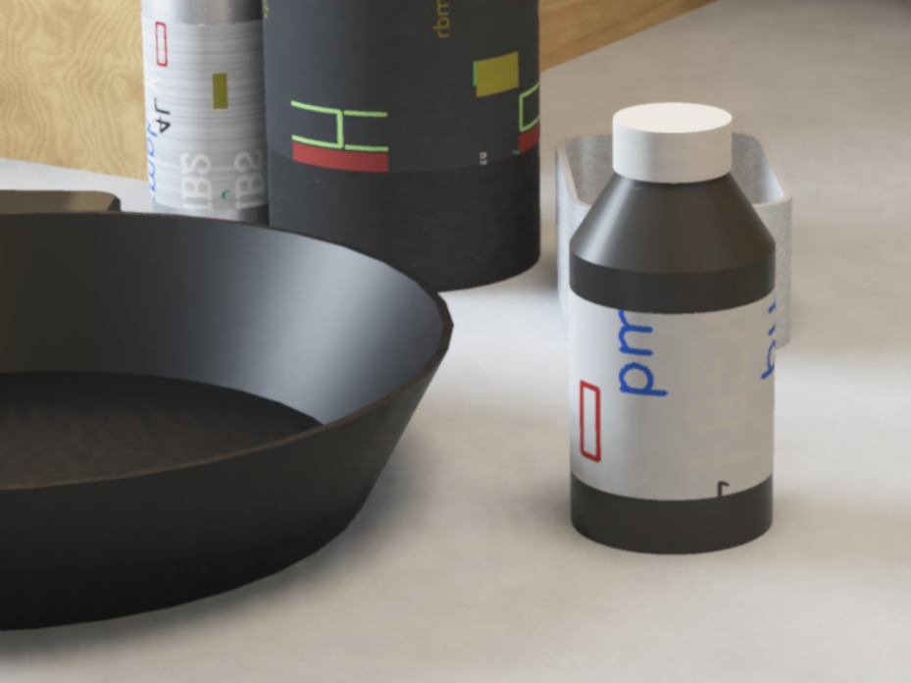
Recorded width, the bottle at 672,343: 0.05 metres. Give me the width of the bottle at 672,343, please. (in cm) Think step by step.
Actual span = 5.0 cm (your figure)
Answer: 5.0 cm
